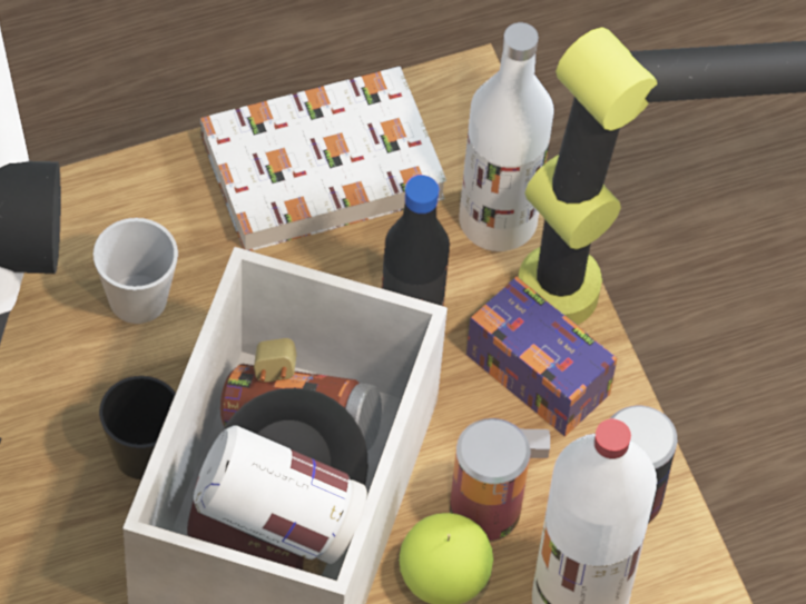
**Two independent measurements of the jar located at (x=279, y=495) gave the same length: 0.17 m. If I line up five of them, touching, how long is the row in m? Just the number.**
0.85

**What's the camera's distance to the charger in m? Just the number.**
3.59

